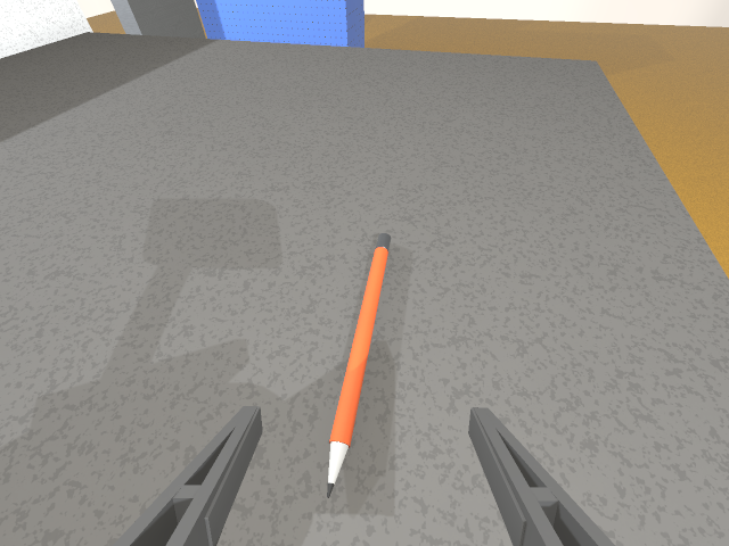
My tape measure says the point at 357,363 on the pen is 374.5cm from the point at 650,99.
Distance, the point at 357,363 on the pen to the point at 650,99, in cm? 374.5cm
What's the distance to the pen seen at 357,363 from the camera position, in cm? 21cm
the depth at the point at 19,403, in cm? 20.8cm
